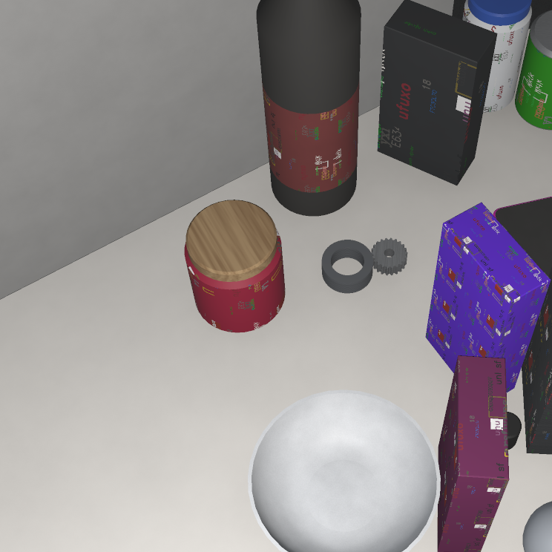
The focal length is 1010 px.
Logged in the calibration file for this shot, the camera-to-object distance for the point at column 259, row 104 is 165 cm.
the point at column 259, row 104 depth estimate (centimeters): 165
